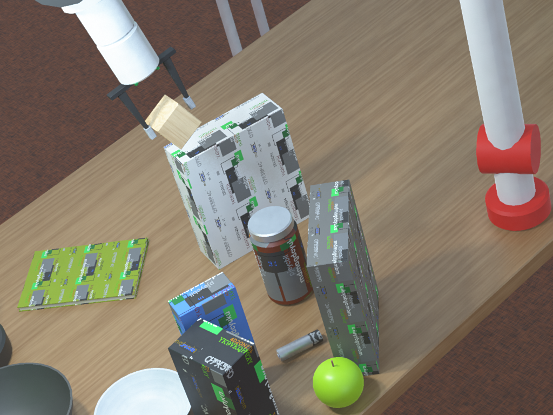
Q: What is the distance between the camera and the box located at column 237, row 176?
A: about 2.14 m
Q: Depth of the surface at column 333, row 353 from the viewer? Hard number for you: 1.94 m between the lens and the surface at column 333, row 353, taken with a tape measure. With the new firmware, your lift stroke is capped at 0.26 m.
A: 1.94 m
